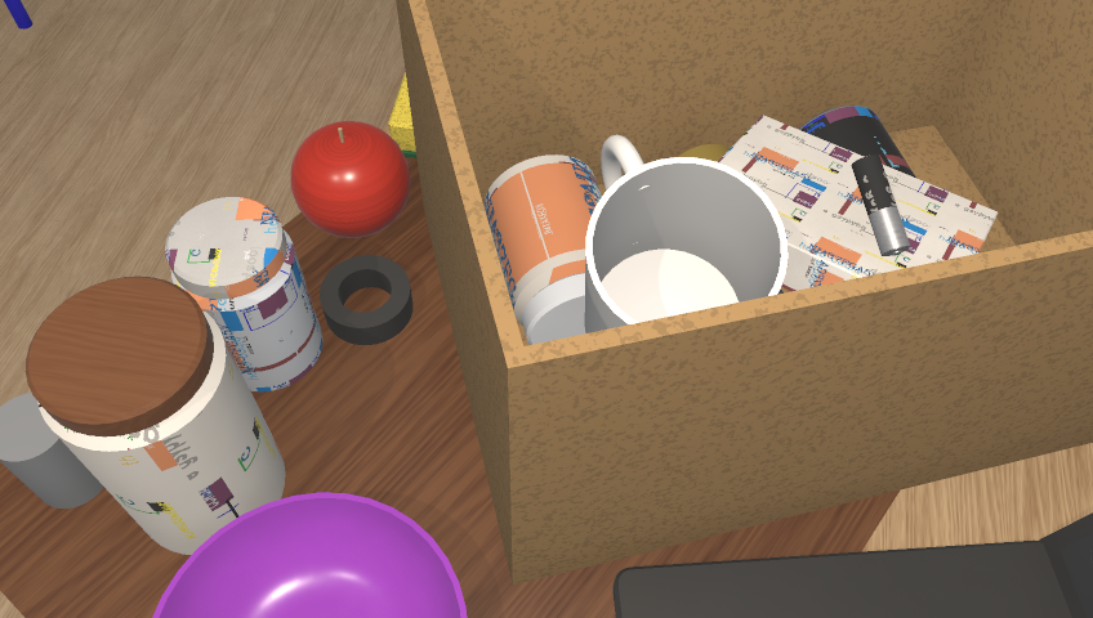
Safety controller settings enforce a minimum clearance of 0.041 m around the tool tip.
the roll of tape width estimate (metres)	0.052
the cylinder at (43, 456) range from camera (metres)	0.452
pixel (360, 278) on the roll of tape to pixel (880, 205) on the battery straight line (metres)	0.306
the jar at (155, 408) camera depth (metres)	0.368
